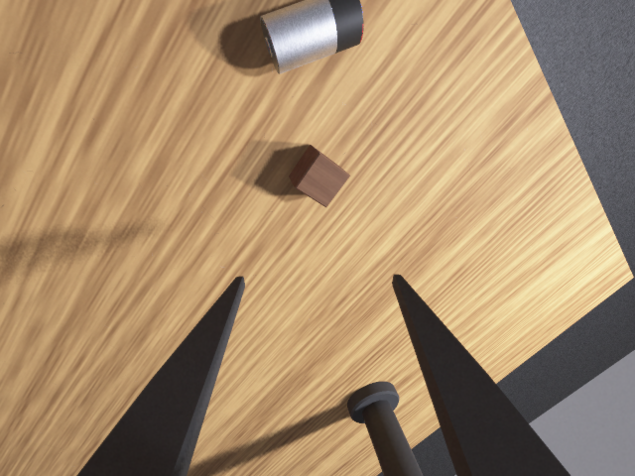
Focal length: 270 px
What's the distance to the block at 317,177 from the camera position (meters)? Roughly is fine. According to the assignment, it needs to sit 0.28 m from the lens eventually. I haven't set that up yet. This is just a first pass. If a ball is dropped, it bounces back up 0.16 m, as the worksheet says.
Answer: 0.22 m
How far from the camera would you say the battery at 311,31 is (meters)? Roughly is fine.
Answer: 0.17 m
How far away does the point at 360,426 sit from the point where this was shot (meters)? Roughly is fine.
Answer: 0.52 m
